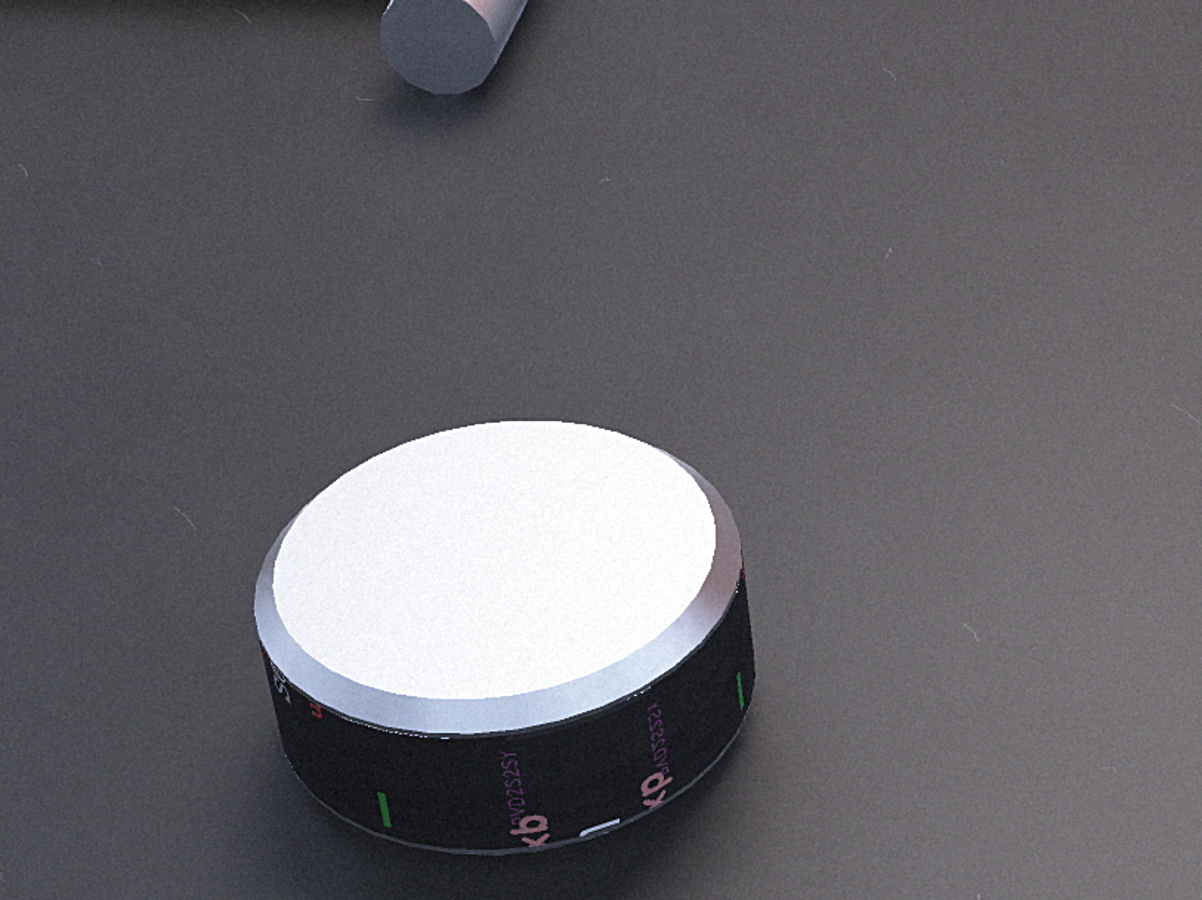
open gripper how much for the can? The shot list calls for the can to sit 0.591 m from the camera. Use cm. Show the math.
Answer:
Depth ≈ 64.9 cm
Edges: (269, 685), (745, 590)
Size in pixels = √((745 − 269)² + (685 − 590)²) = 485 px
Focal length ≈ 3810 px
Real size = depth × size in pixels ÷ focal length = 64.9 × 485 ÷ 3810 = 8.3 cm
